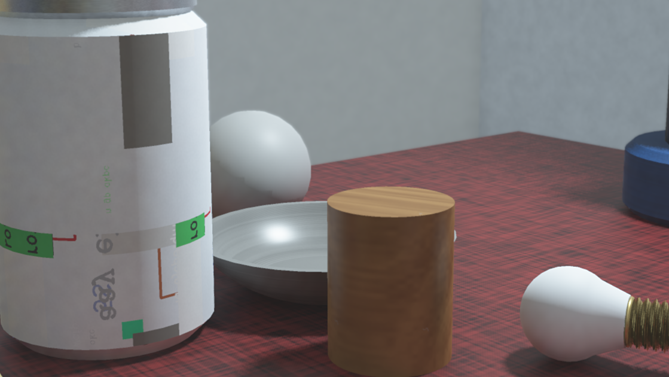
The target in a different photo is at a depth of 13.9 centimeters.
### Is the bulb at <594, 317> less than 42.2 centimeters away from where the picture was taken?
yes

